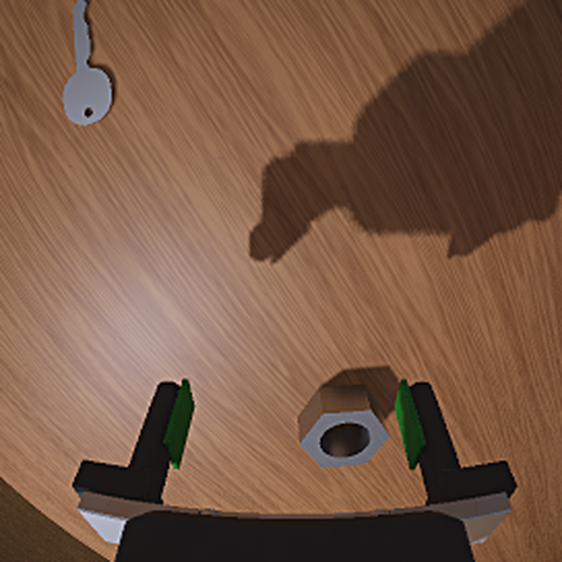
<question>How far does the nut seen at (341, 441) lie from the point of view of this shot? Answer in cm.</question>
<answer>Relative to the camera, the nut seen at (341, 441) sits at a depth of 19 centimeters.</answer>
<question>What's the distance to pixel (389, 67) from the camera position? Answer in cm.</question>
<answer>The distance between the lens and pixel (389, 67) is 13.1 centimeters.</answer>
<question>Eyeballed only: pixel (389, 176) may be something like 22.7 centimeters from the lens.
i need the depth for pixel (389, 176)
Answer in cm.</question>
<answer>The range from the camera to pixel (389, 176) is 14.8 centimeters.</answer>
